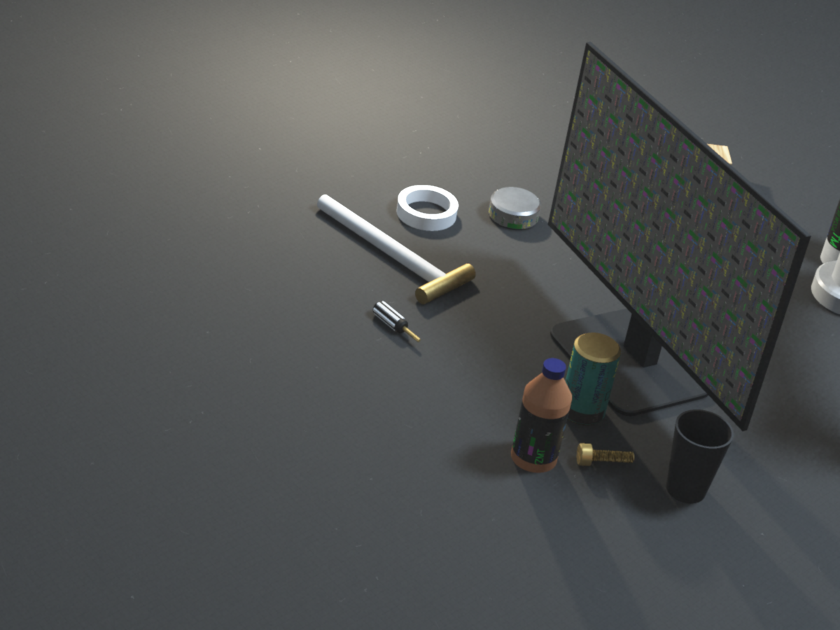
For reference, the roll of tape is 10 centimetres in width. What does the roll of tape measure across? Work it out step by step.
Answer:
True size ≈ 10.0 cm (from the question)
No estimate is needed, so the answer is 10.0 cm.
